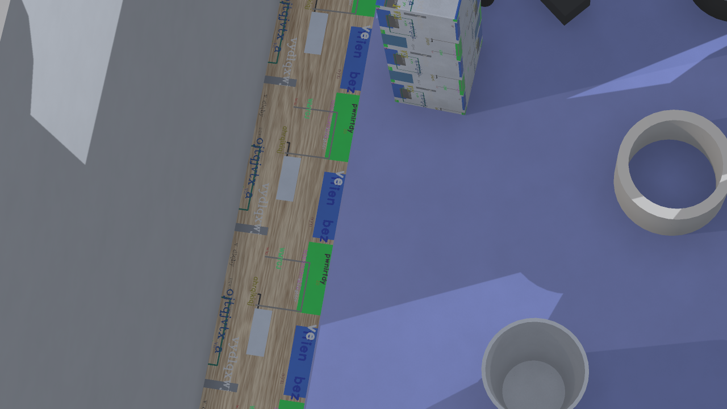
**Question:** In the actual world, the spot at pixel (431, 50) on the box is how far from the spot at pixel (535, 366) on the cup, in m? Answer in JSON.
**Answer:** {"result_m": 0.3}

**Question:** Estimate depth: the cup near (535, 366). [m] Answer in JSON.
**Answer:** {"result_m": 1.3}

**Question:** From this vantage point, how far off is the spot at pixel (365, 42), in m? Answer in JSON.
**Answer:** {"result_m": 2.3}

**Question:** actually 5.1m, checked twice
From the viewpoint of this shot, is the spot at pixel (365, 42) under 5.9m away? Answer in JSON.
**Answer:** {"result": true}

